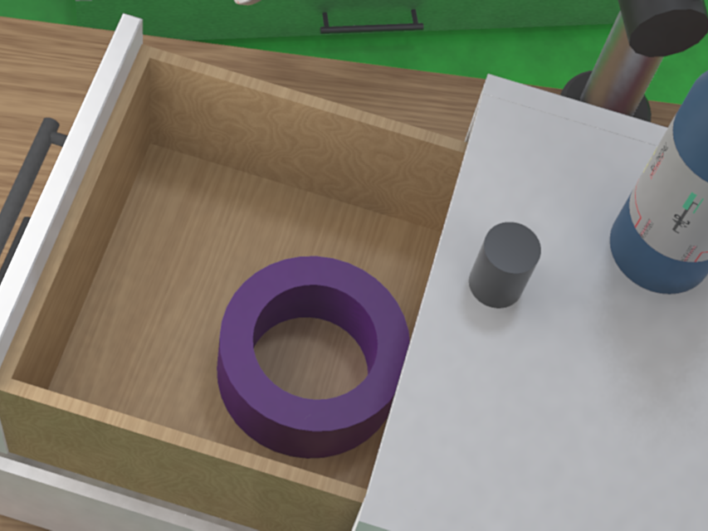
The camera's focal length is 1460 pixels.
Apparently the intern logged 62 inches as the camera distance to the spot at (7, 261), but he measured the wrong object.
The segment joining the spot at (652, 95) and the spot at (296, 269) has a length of 58 inches.
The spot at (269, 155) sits 38 inches from the camera.
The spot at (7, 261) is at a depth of 40 inches.
